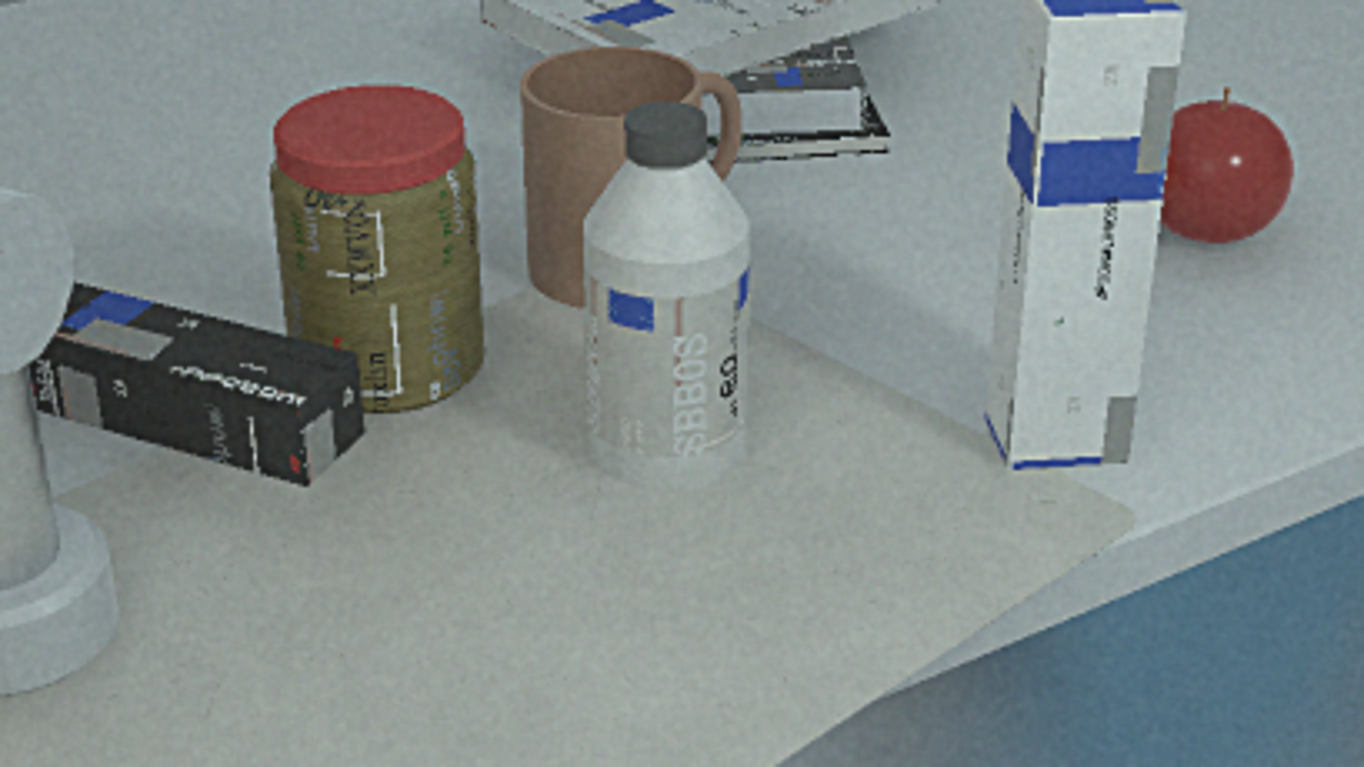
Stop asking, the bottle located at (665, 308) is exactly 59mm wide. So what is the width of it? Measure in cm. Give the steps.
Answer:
Actual size = 5.9 cm (from the question)
There's nothing to calculate: the width is 5.9 cm.
